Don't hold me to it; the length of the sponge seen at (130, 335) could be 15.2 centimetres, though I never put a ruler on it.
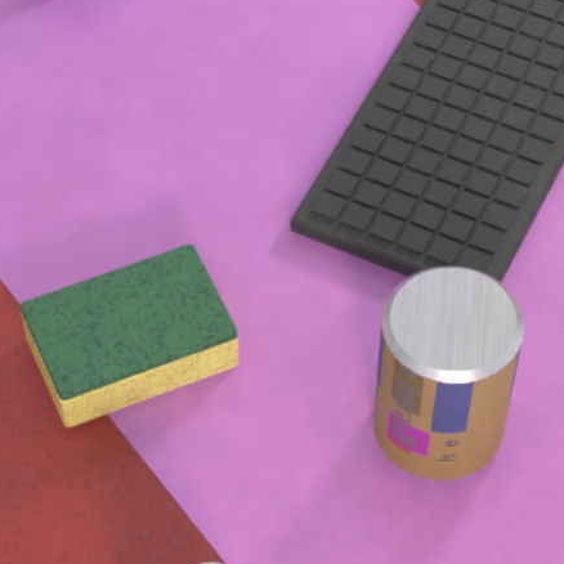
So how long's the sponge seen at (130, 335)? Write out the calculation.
Distance from the camera ~ 107.8 cm
Opposite edges: (39, 367), (222, 300)
Size in the image = sqrt((222 - 39)**2 + (367 - 300)**2) = 195 px
Focal length ~ 1890 px
Real size = distance from the camera * size in the image / focal length = 107.8 * 195 / 1890 = 11.1 cm
